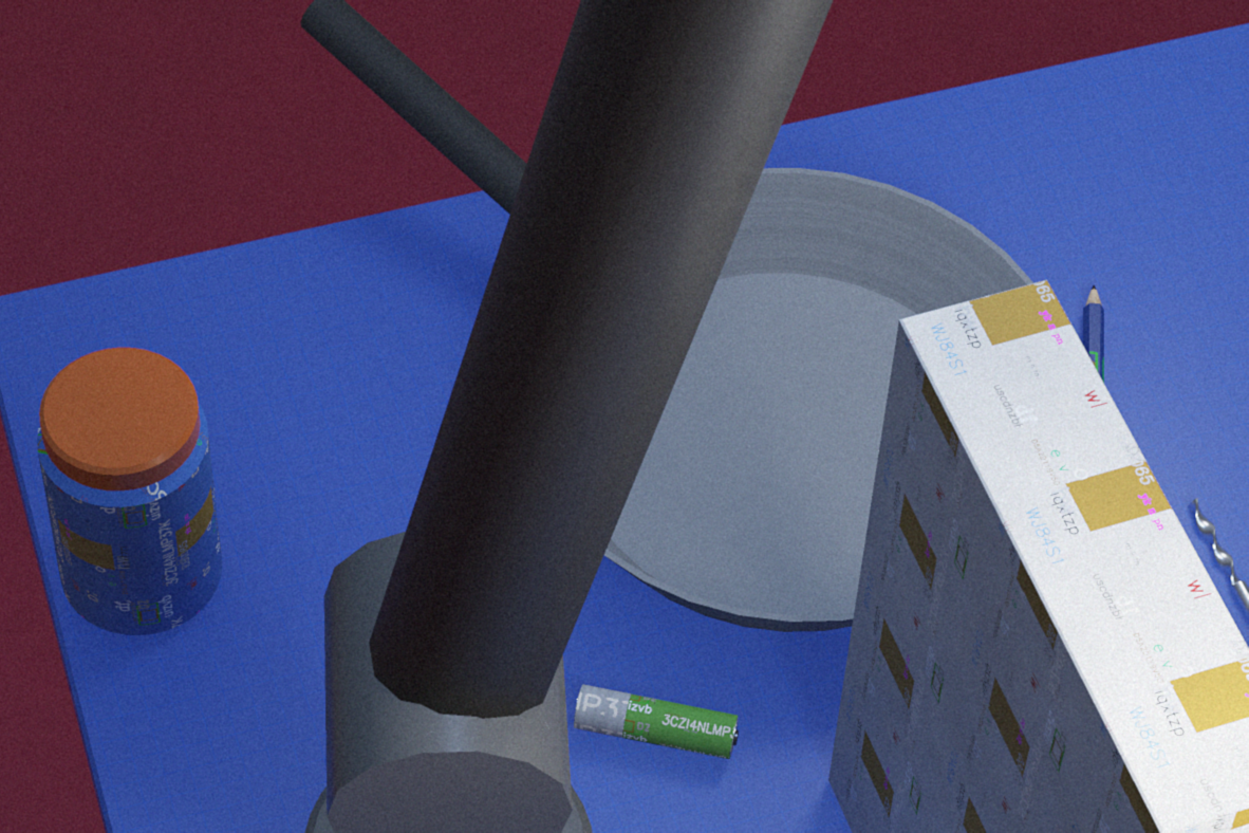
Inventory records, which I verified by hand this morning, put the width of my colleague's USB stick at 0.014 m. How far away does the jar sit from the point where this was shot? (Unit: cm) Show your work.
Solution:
Real size ≈ 6.6 cm
Opposite edges: (46, 500), (212, 482)
Size in pixels = √((212 − 46)² + (500 − 482)²) = 167 px
Focal length ≈ 3510 px
Depth = focal length × real size ÷ size in pixels = 3510 × 6.6 ÷ 167 = 138.7 cm
